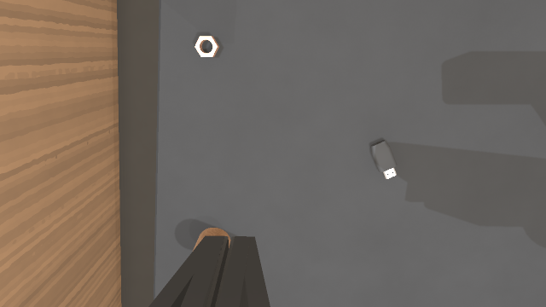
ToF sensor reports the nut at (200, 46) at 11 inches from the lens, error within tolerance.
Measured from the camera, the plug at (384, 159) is 12 inches away.
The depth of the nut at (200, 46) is 11 inches.
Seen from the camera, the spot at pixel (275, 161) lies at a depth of 12 inches.
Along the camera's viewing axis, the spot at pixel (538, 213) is 13 inches out.
